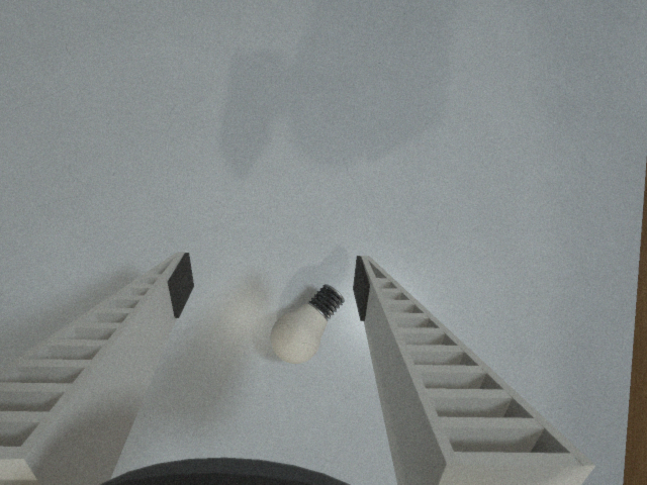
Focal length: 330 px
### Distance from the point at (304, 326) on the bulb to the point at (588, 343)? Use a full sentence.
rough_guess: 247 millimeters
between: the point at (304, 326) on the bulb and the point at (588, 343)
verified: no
Taking depth into account, the point at (304, 326) on the bulb and the point at (588, 343) are 226 millimeters apart.

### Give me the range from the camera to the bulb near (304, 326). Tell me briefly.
The depth of the bulb near (304, 326) is 183 millimeters.

